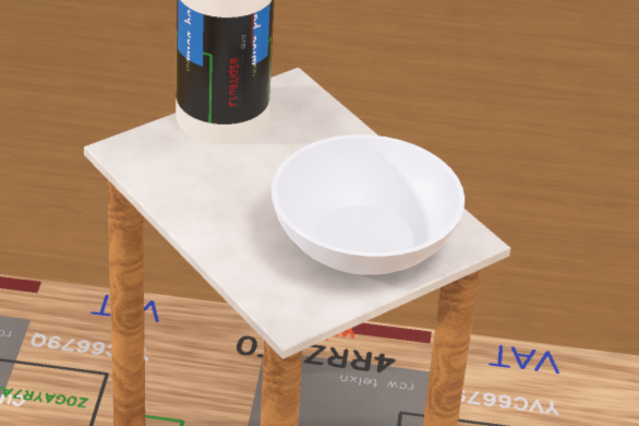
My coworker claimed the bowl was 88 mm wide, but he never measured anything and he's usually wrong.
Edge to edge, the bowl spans 107 mm.
